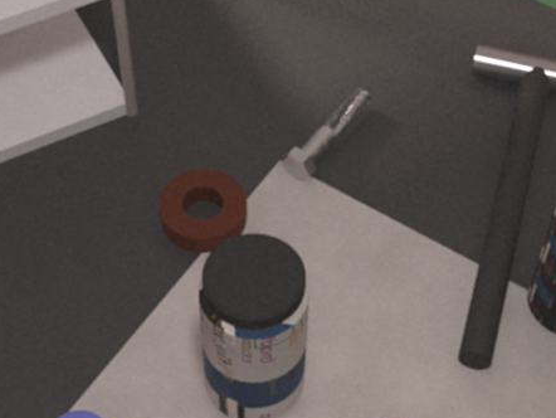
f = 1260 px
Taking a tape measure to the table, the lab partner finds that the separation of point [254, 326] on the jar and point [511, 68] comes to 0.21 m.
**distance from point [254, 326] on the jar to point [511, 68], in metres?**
0.21 m.

